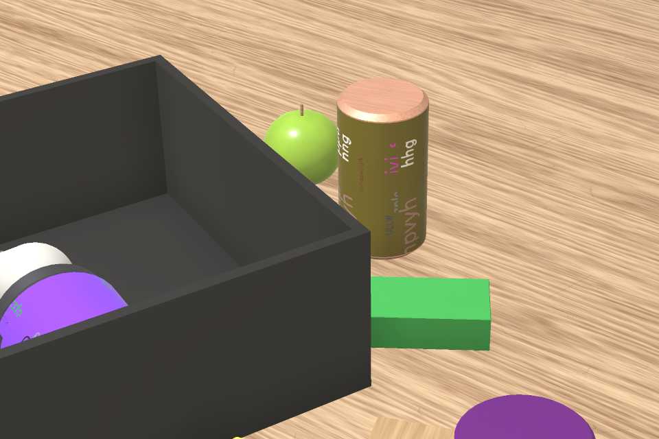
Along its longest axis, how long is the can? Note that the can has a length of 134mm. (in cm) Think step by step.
Real size: about 13.4 cm (as stated)
Answer: 13.4 cm
